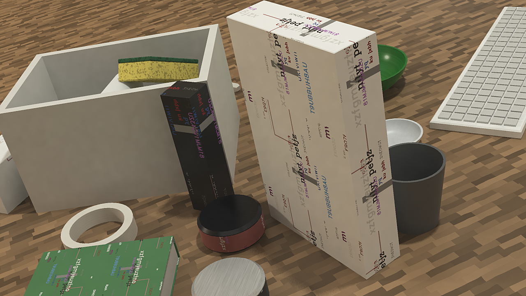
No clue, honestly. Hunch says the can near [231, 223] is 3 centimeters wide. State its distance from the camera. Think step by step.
Real size: about 8.2 cm
Edges: (199, 231), (263, 215)
Size in pixels = sqrt((263 - 199)^2 + (231 - 215)^2) = 66 px
Focal length: about 700 px
Depth = focal length * real size / size in pixels = 700 * 8.2 / 66 = 87.0 cm
